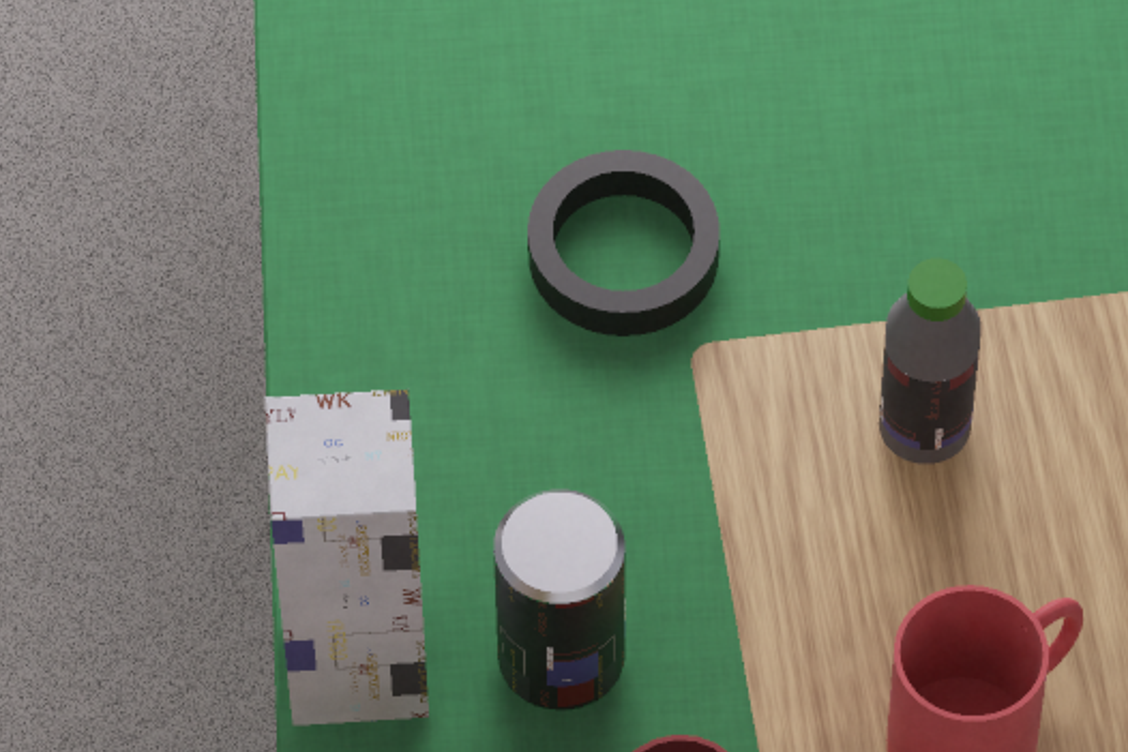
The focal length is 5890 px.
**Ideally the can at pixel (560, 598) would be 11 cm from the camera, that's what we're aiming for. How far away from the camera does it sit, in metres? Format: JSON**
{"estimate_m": 2.94}

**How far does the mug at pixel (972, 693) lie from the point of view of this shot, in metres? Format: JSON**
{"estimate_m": 3.05}

